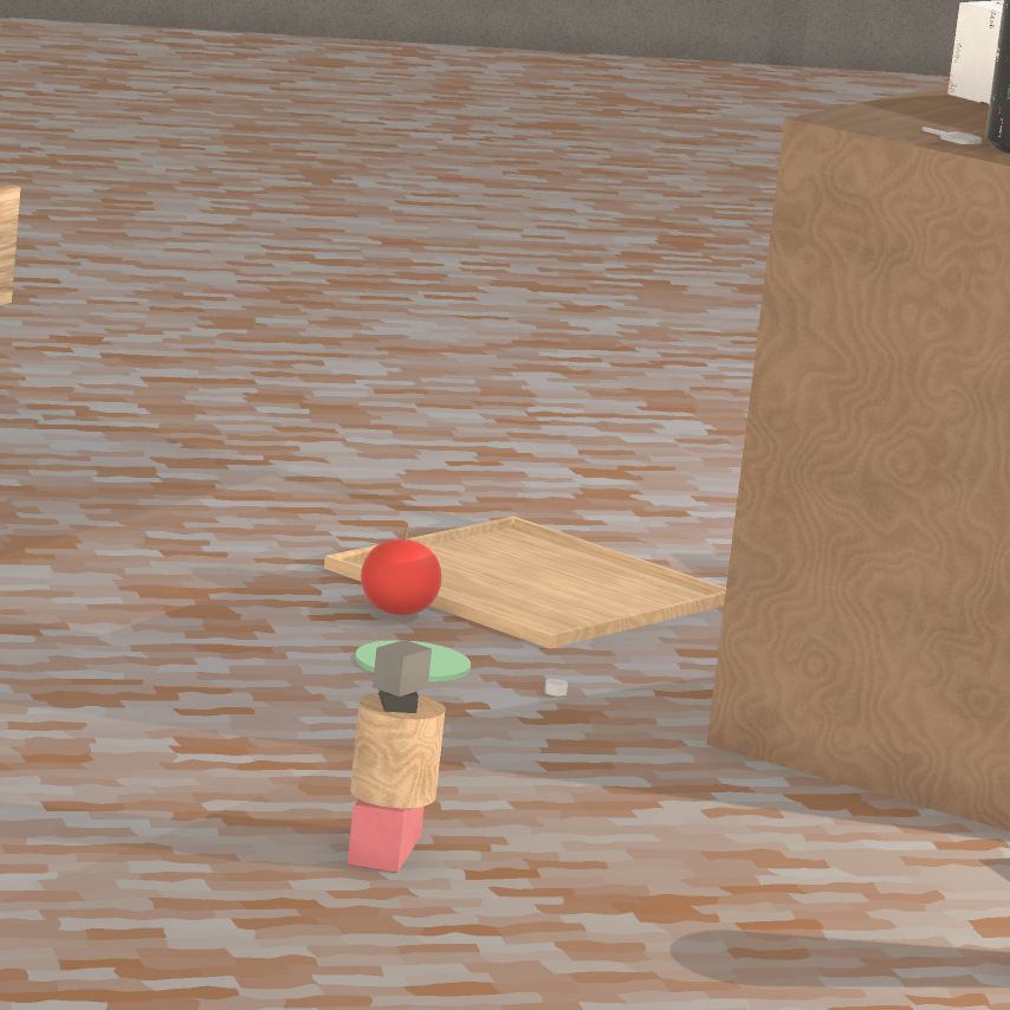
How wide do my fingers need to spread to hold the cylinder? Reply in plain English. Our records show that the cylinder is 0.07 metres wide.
0.07 metres wide.
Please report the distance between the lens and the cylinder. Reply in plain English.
3.66 metres from the camera.
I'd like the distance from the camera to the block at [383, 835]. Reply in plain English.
The depth is 3.67 metres.
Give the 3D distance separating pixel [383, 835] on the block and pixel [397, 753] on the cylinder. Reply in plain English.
Straight line: 0.07 metres.
